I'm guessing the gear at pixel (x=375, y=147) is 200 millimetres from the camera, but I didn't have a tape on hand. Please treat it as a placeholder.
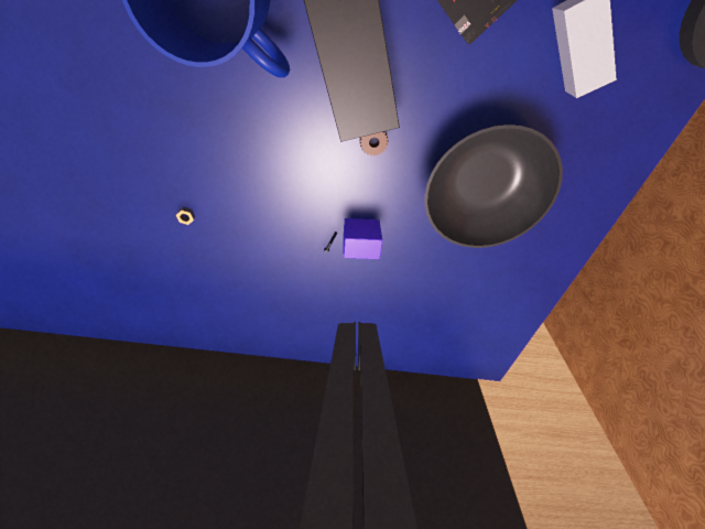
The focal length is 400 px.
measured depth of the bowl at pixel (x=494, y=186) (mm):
435
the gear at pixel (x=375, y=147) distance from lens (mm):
398
